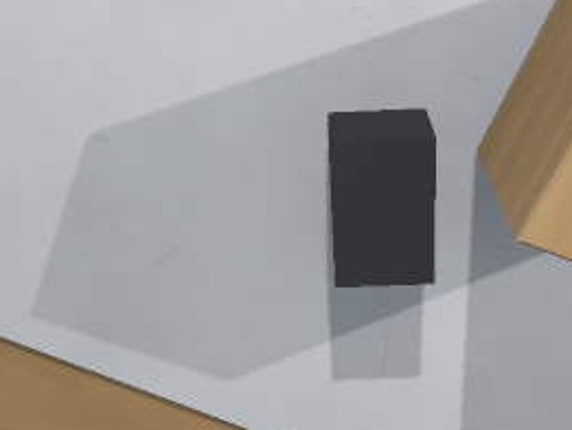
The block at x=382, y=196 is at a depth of 24.1cm.
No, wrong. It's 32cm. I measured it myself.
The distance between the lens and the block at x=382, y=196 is 32cm.
